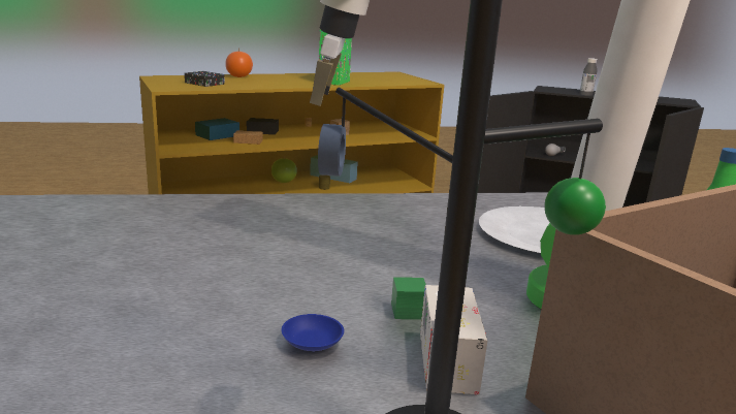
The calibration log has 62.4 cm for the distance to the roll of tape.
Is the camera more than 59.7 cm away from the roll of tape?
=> Yes
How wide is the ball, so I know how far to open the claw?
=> 5.5 cm
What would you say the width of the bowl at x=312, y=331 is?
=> 8.9 cm
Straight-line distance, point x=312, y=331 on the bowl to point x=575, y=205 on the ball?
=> 44.8 cm
